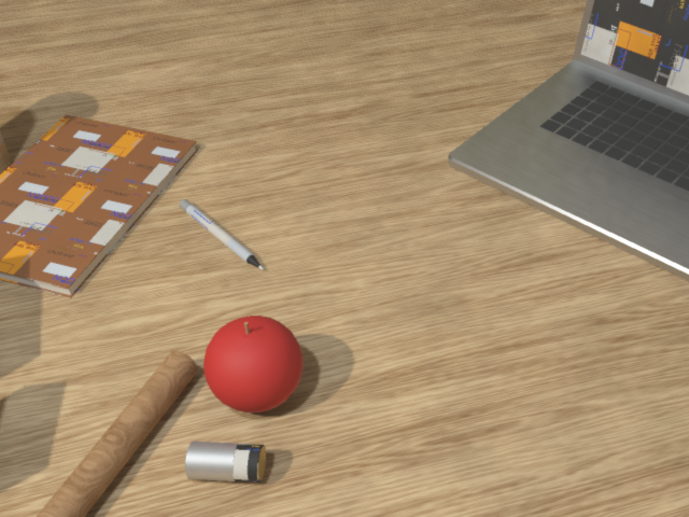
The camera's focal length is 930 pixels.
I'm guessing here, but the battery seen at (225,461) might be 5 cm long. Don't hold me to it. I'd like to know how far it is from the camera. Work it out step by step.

Physical span ≈ 5.4 cm
Opposite edges: (185, 459), (265, 463)
Span in the image = √((265 - 185)² + (463 - 459)²) = 80 px
Distance from the camera = focal length · physical span / span in the image = 930 · 5.4 / 80 = 62.8 cm
